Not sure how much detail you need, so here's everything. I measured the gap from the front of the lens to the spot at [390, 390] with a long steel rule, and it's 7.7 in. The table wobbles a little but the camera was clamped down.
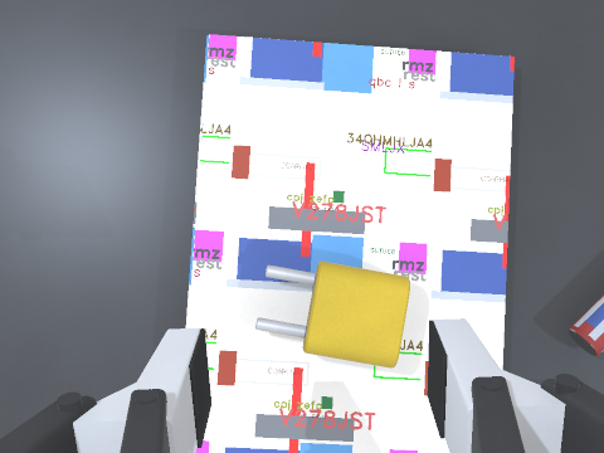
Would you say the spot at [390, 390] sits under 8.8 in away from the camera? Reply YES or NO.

YES

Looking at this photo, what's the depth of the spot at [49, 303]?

8.1 in

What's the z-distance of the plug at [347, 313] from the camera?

7.1 in

